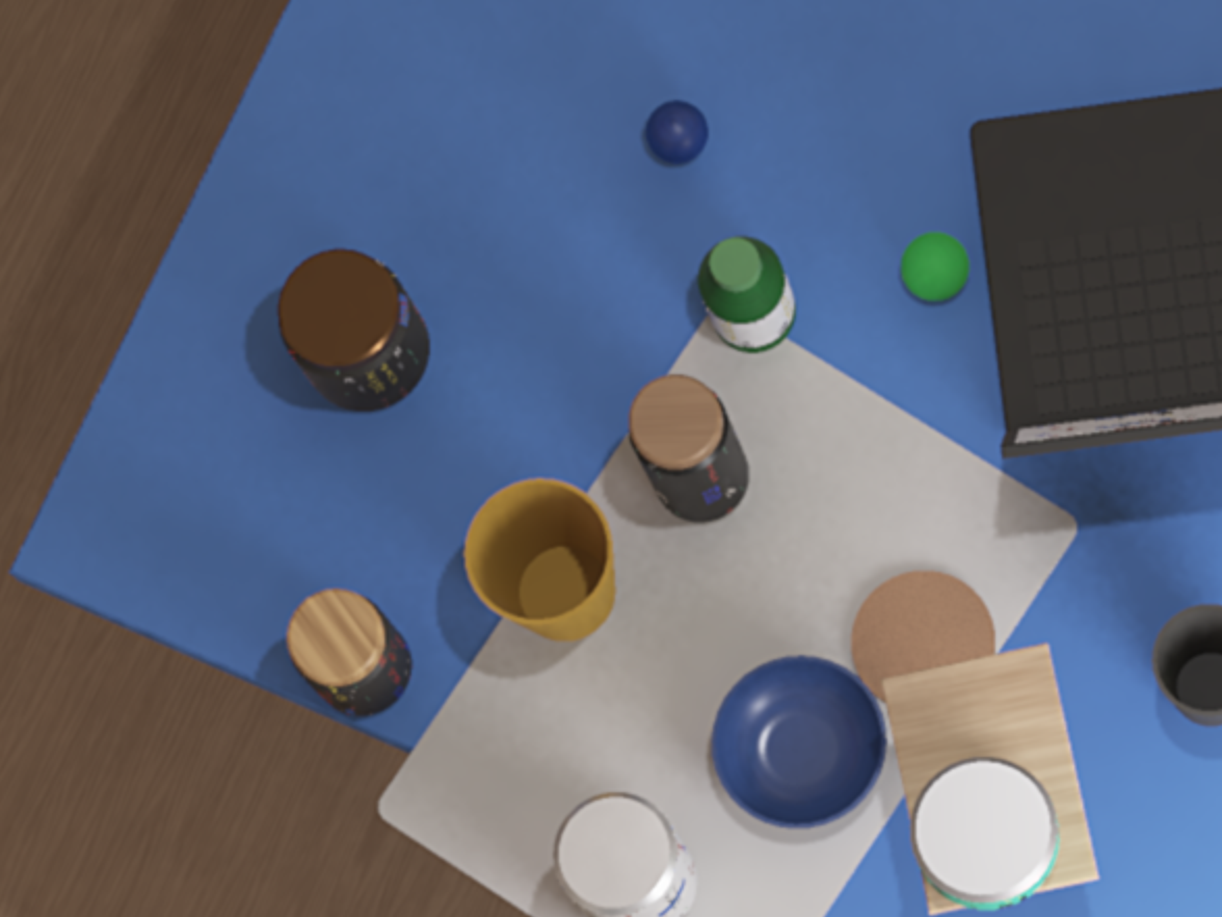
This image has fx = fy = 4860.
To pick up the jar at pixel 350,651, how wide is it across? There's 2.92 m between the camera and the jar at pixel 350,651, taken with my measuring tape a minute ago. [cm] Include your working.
Distance from the camera = 292.0 cm (from the question)
Edges: (313, 688), (385, 616)
Apparent size = √((385 − 313)² + (688 − 616)²) = 102 px
Real size = distance from the camera × apparent size ÷ focal length = 292.0 × 102 ÷ 4860 = 6.1 cm
